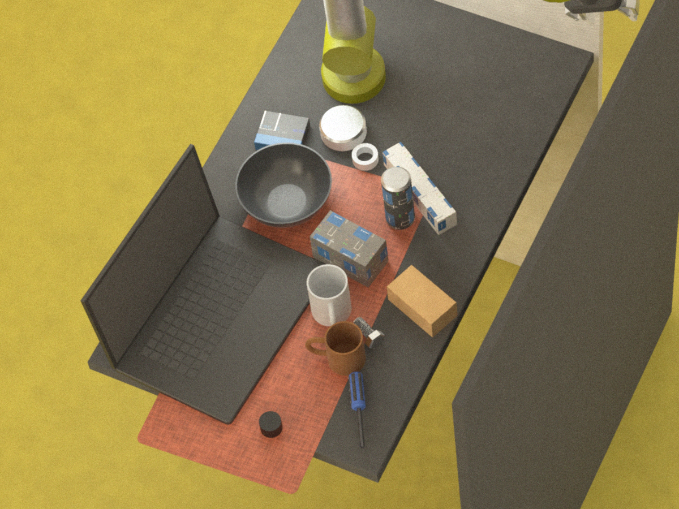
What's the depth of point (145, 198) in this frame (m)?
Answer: Looks like 5.48 metres.
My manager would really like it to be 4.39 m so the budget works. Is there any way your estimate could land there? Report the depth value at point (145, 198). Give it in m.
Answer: Estimated at 5.48 metres.
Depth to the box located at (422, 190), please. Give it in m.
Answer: About 4.34 metres.
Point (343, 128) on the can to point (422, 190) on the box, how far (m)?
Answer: approx 0.21 metres
